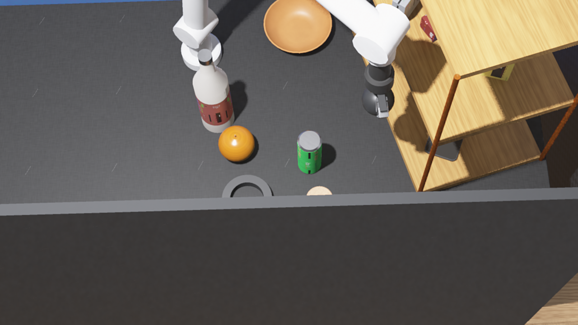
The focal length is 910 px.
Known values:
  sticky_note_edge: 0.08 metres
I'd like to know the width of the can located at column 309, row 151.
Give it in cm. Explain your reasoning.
Distance from the camera ≈ 197.0 cm
Opposite edges: (297, 151), (321, 151)
Span in the image = 321 − 297 = 24 px
True span = distance from the camera × span in the image / focal length = 197.0 × 24 / 910 = 5.2 cm
